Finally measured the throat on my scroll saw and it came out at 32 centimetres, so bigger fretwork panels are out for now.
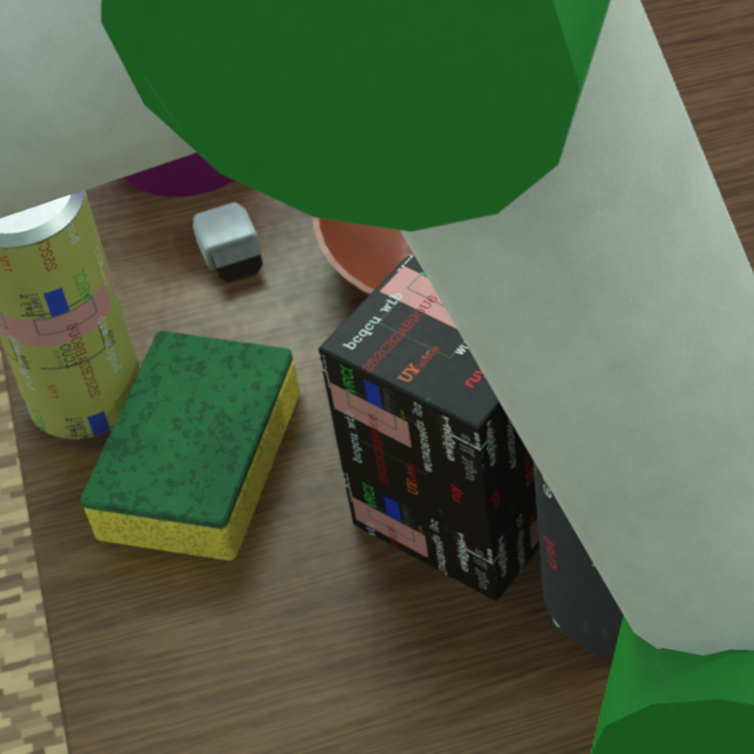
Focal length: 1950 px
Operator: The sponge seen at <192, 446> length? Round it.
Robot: 10 centimetres
